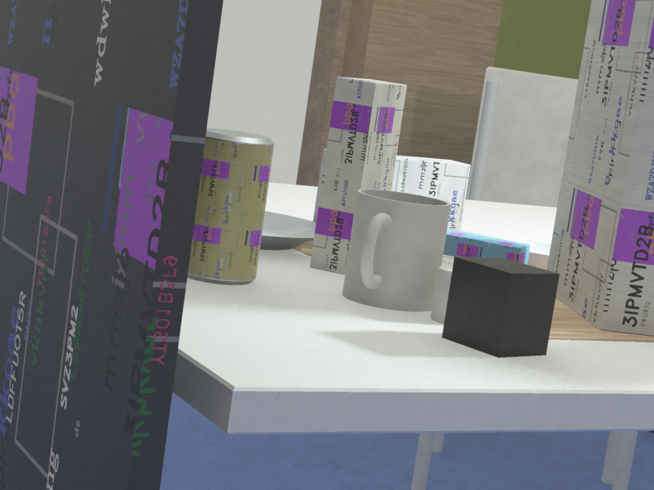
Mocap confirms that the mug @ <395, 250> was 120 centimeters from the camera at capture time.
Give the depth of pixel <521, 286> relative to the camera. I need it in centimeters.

107.6 centimeters

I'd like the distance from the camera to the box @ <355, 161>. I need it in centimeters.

133.8 centimeters

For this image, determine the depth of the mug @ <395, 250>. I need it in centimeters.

120 centimeters

